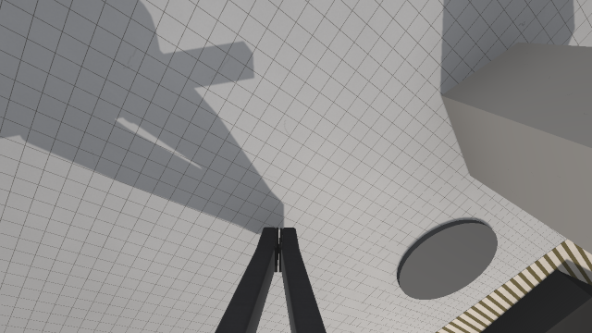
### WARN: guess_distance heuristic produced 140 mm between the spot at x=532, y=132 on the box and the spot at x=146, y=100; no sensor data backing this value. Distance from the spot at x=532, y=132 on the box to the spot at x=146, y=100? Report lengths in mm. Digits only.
161

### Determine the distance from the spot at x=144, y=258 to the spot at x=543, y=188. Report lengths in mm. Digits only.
211

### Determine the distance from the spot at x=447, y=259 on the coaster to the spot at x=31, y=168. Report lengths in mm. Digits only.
271

